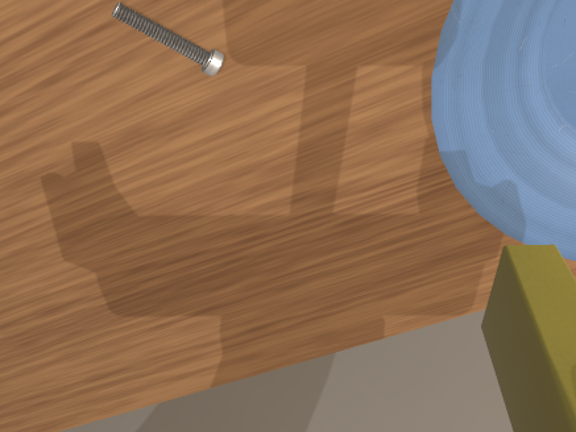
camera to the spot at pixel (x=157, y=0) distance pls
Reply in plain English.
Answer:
The spot at pixel (x=157, y=0) has a depth from the camera of 7.9in.
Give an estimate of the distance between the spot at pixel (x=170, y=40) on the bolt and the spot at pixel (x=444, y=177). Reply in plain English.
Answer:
The Euclidean distance from the spot at pixel (x=170, y=40) on the bolt to the spot at pixel (x=444, y=177) measures 4.2in.
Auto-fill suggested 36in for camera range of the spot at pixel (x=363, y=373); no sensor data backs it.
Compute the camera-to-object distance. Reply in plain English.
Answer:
Along the camera's viewing axis, the spot at pixel (x=363, y=373) is 18.7in out.
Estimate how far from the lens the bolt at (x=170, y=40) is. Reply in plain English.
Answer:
The z-distance from the camera to the bolt at (x=170, y=40) is 8.1in.
